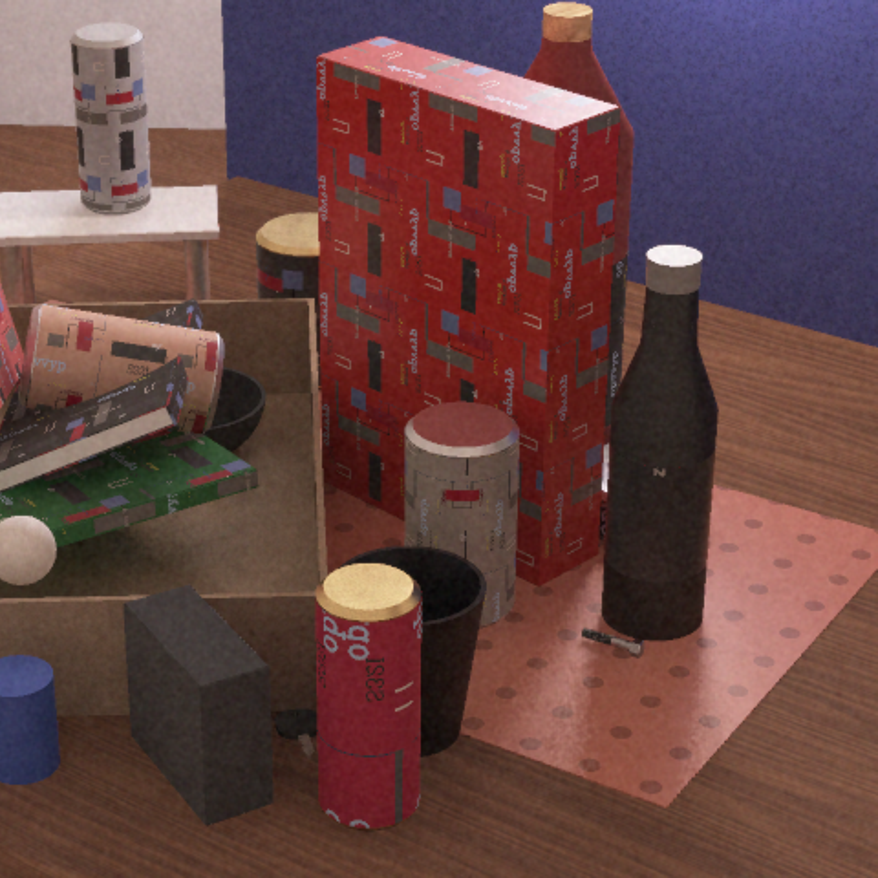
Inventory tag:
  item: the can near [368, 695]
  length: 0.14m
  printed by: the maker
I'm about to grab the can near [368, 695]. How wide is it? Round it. 0.05m
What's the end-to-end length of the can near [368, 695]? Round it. 0.14m
